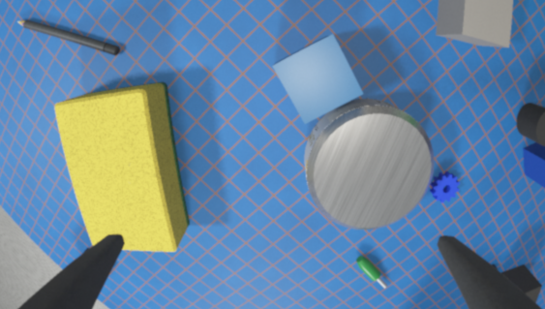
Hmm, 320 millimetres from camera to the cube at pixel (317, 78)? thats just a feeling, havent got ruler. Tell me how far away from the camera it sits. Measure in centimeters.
About 17.1 centimetres from the camera.

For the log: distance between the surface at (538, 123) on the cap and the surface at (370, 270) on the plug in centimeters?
Roughly 18.1 centimetres in a straight line.

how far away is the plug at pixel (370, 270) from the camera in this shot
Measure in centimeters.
Its depth is about 24.4 centimetres.

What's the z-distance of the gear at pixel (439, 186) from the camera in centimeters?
I'd say 22 centimetres.

